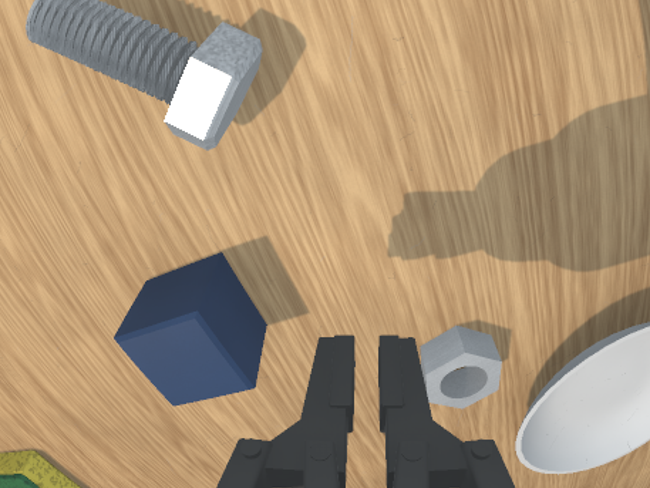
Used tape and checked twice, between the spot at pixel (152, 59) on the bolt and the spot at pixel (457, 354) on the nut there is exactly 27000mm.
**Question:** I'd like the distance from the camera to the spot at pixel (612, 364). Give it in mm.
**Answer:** Close to 184mm.

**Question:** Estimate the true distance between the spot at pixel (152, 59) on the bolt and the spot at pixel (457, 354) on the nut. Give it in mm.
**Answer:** Roughly 147mm. The 27000mm figure must have the wrong number or unit.

